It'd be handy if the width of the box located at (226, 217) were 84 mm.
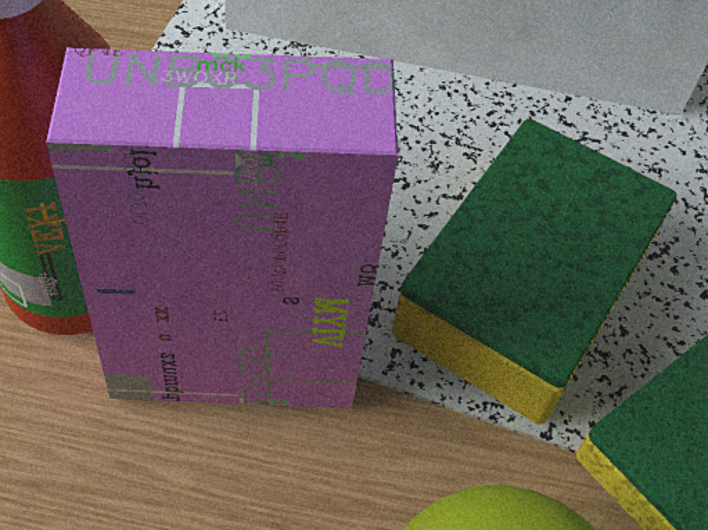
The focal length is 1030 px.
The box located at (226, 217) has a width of 96 mm.
